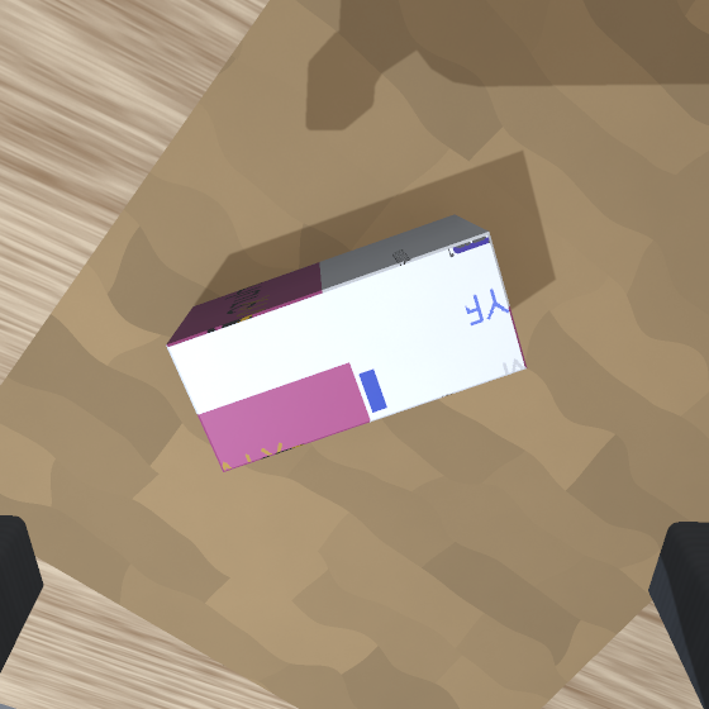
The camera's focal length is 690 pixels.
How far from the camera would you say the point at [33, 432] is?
27.3 centimeters
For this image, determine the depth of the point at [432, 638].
31.4 centimeters
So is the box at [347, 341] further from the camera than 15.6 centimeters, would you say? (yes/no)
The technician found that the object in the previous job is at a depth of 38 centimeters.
yes
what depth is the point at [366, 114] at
24.5 centimeters
